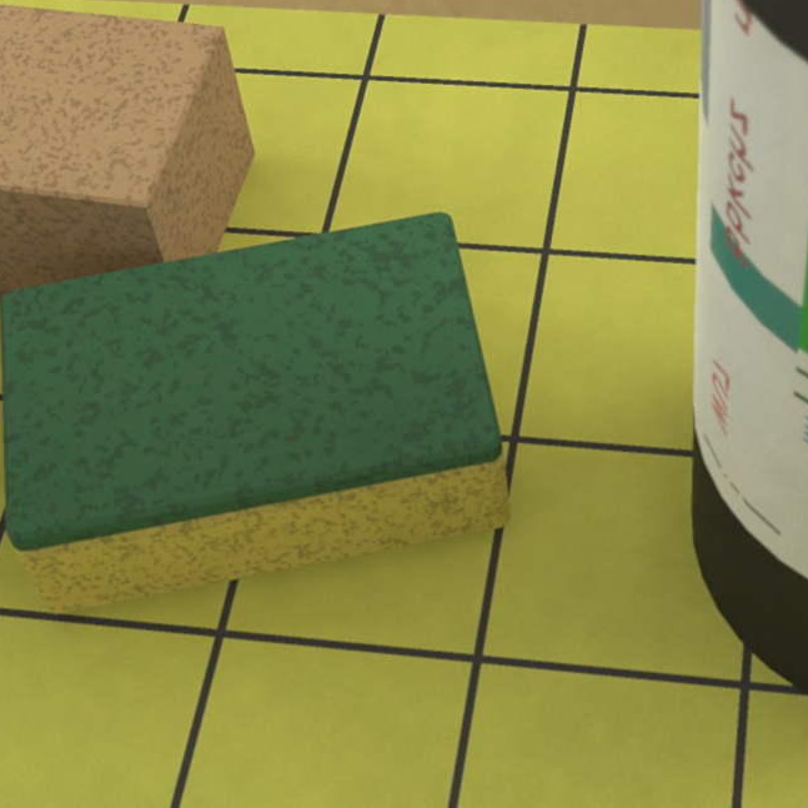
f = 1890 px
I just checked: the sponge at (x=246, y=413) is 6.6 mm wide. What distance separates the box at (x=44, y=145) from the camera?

39 cm from the camera.

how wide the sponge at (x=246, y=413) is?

Roughly 6.6 cm. The 6.6 mm figure must have the wrong number or unit.

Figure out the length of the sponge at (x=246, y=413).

Somewhere around 9.3 cm.

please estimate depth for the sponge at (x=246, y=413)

Somewhere near 35.9 cm.

